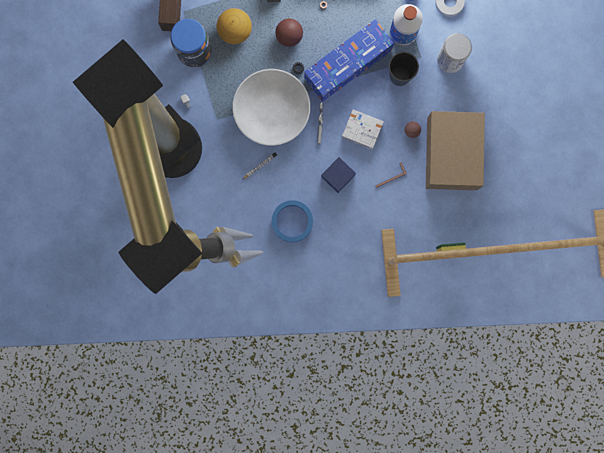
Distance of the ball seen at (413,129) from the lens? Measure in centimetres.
It's about 237cm away.
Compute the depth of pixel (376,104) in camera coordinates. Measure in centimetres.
That's 241cm.
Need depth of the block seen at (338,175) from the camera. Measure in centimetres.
236cm, roughly.
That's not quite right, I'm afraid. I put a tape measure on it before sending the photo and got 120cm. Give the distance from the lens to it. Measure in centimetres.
That's 120cm.
